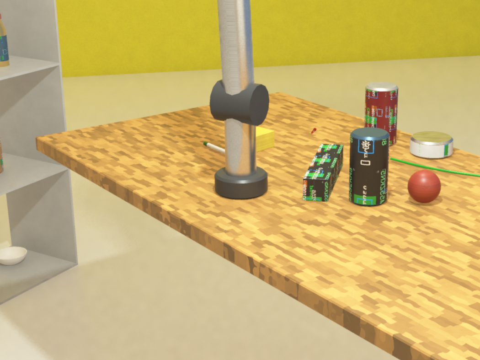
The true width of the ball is 0.05 m.
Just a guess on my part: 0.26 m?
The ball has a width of 0.05 m.
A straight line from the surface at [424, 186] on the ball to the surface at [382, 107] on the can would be 0.34 m long.
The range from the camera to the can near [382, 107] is 1.83 m.
